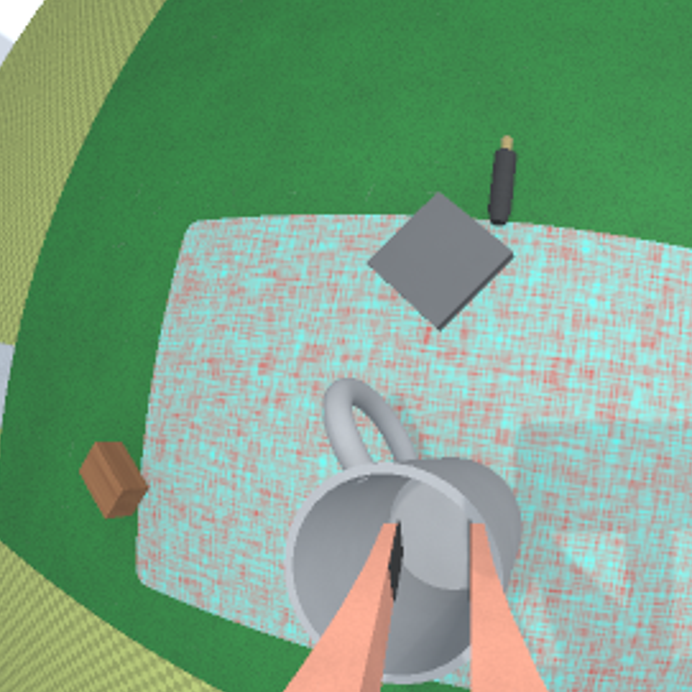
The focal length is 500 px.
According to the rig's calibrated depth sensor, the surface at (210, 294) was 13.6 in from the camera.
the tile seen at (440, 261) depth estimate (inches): 10.8
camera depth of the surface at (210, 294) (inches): 13.6
